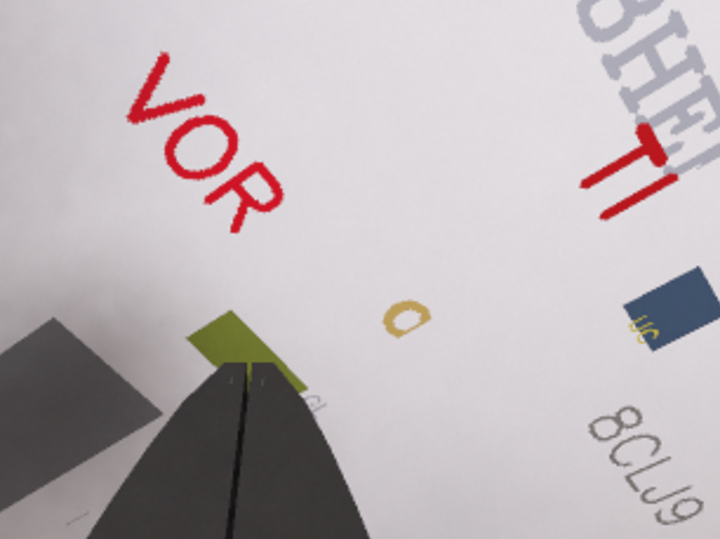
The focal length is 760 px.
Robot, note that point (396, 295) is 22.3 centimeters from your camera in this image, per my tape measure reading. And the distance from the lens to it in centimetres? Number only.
22.3

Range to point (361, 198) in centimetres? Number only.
20.5

